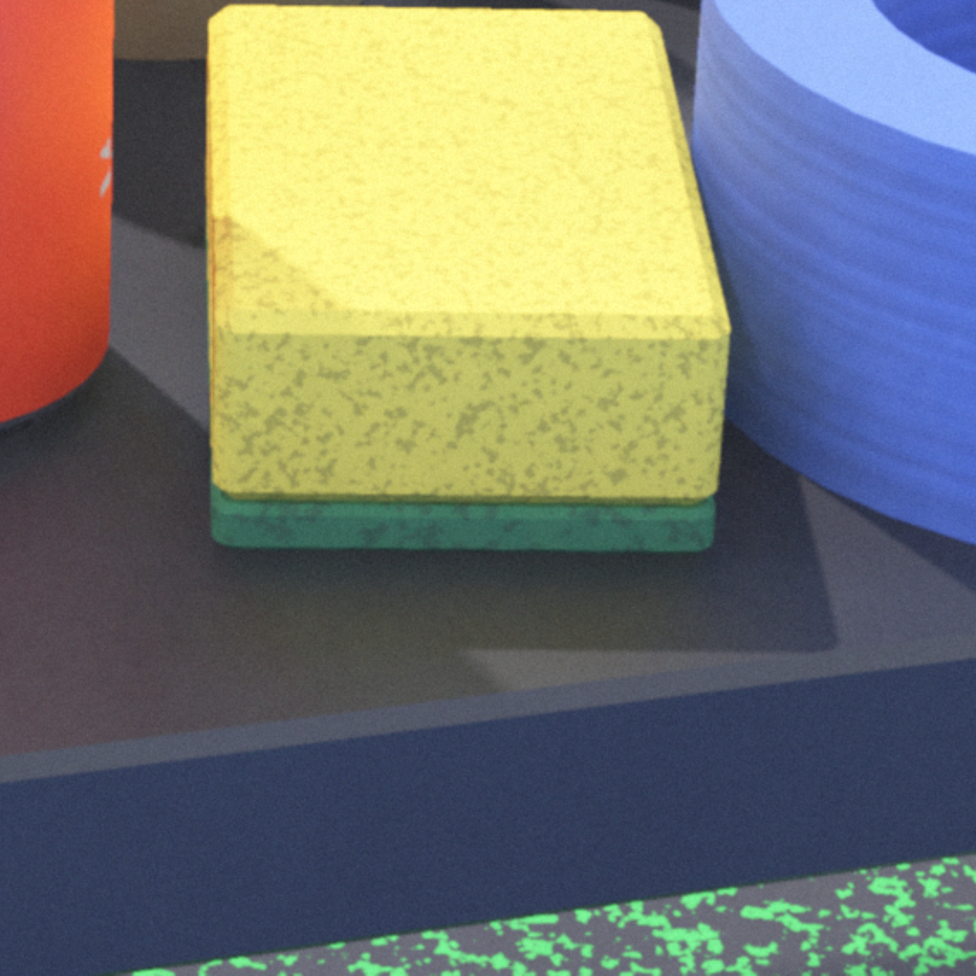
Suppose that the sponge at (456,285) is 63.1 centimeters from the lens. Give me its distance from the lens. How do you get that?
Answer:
Depth = 63.1 cm (your figure)
There's nothing to calculate: the depth is 63.1 cm.
